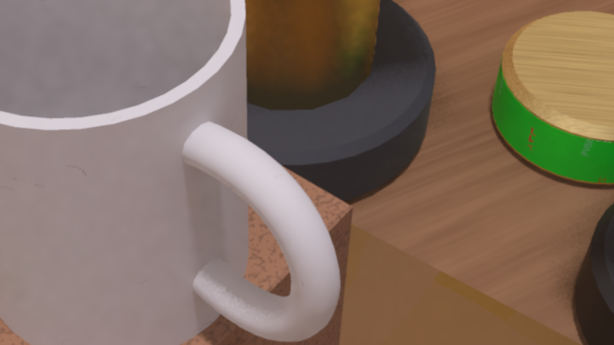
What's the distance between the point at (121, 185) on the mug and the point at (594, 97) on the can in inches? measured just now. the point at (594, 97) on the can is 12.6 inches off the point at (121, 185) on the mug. It's 12.6 inches, as stated.
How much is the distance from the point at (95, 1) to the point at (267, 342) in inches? I get 4.4 inches.
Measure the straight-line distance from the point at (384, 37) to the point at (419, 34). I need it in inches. Straight line: 0.7 inches.
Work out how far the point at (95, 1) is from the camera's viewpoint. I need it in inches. 10.8 inches from the camera.
